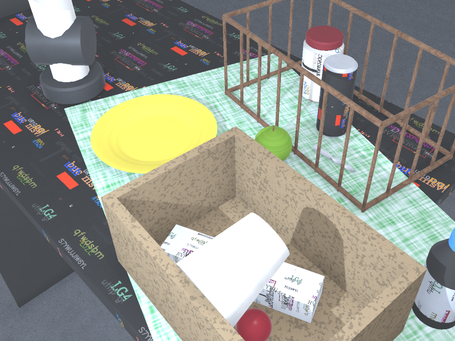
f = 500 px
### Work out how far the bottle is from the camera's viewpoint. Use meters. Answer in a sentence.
Its depth is about 0.524 m.

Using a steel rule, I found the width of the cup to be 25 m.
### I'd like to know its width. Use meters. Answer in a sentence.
25 m can't be right. It looks like about 0.09 m.

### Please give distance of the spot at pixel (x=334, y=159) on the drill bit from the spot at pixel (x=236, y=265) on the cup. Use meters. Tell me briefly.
Looks like 0.366 m.

